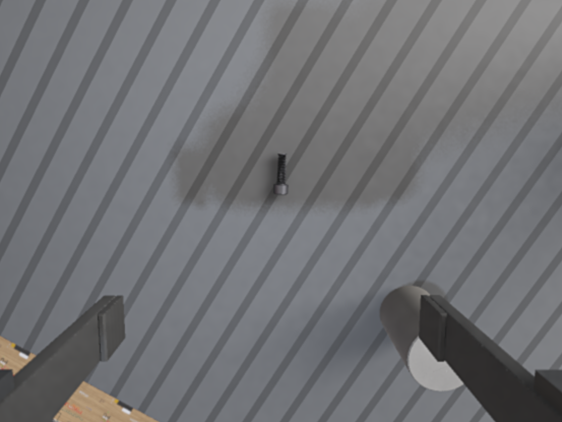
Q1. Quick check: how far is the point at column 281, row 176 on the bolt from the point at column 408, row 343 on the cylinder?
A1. About 118 mm

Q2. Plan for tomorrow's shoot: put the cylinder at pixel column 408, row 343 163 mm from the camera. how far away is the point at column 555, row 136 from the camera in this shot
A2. About 272 mm

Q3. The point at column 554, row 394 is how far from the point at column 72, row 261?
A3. About 276 mm

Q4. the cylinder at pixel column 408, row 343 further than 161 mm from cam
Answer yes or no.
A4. Yes

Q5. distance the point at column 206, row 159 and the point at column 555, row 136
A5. About 216 mm

